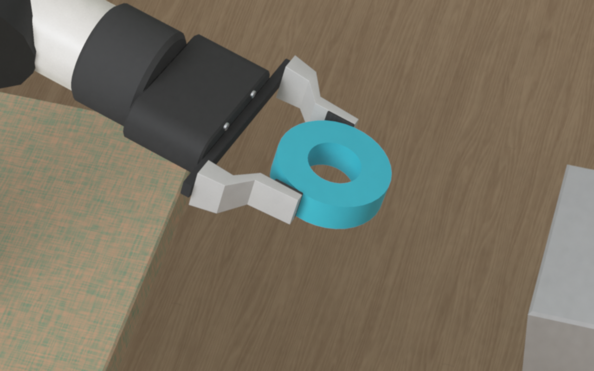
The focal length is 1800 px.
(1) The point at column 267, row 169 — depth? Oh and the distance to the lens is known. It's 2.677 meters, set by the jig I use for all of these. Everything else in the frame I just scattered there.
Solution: Depth: 2.677 meters.
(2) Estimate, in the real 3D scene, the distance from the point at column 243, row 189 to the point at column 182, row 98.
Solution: 0.068 meters
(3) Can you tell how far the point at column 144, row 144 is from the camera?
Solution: 1.032 meters from the camera.
